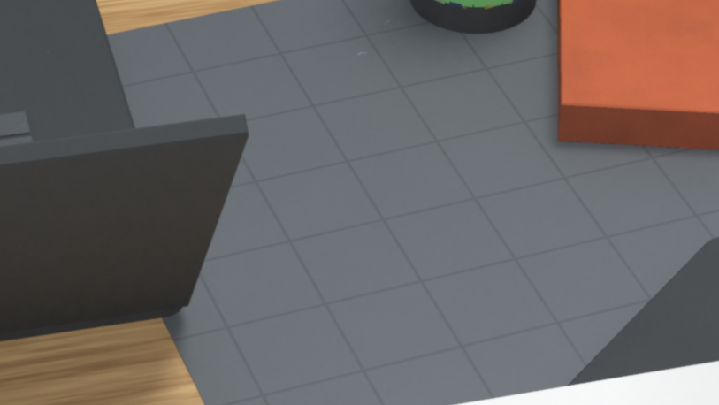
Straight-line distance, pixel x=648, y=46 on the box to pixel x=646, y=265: 13.7 cm.
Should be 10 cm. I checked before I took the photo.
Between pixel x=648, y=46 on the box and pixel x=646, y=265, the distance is 10 cm.
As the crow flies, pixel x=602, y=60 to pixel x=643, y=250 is 8.4 cm.
